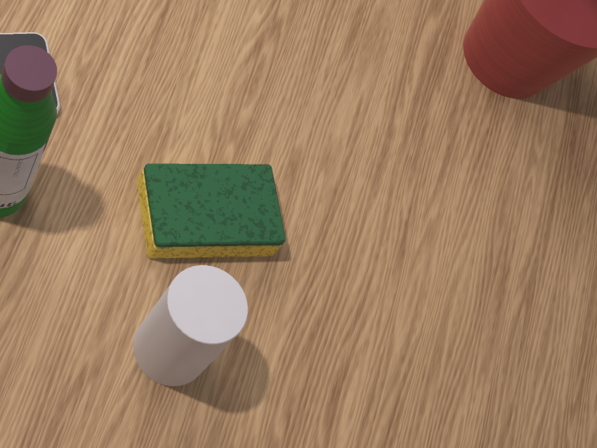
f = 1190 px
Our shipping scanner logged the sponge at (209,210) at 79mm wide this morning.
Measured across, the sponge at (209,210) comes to 79mm.
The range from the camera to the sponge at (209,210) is 986mm.
